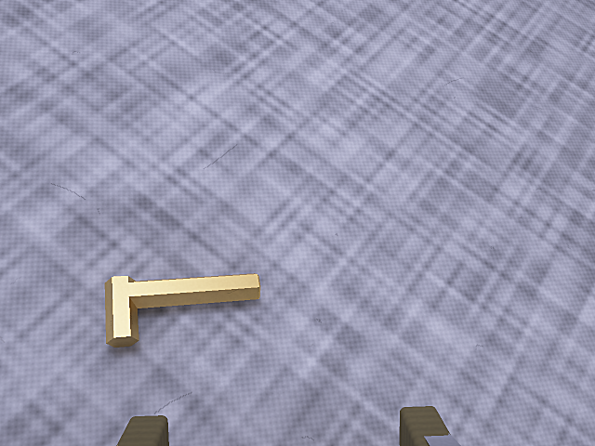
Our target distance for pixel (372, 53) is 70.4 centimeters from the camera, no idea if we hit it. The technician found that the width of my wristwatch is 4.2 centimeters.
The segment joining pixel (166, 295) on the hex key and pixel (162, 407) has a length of 3.1 centimeters.
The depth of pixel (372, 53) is 26.4 centimeters.
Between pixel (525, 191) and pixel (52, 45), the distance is 18.4 centimeters.
